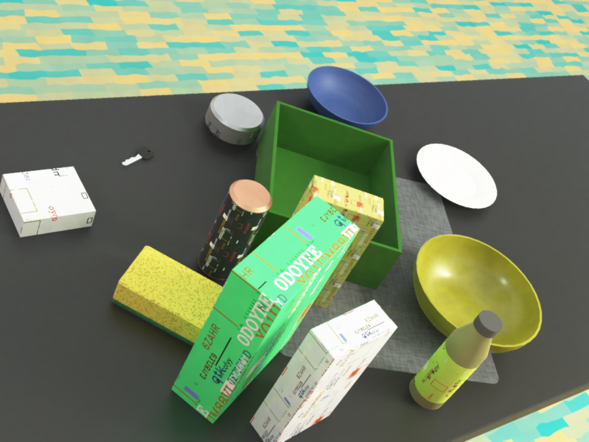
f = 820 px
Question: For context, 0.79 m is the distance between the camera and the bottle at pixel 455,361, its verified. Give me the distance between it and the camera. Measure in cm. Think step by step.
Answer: Distance ≈ 79.0 cm (given)
So the depth is 79.0 cm.
